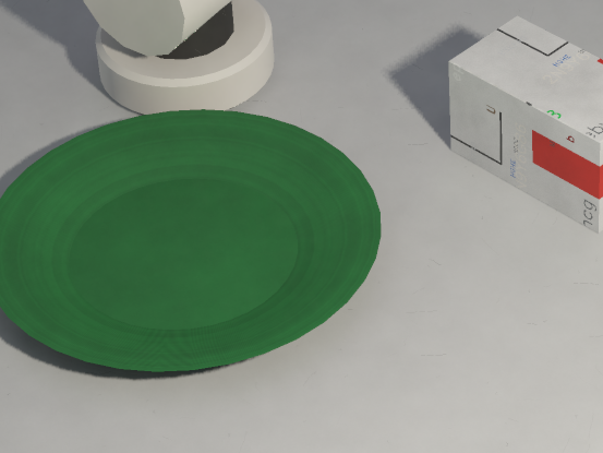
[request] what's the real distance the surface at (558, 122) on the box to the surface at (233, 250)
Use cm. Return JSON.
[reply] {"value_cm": 22}
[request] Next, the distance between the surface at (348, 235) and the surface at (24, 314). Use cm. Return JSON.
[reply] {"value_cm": 21}
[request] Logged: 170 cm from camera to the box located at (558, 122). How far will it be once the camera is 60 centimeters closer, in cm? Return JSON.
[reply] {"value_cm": 110}
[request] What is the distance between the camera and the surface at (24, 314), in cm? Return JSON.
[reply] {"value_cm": 167}
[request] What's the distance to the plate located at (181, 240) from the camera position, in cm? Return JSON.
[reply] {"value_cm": 174}
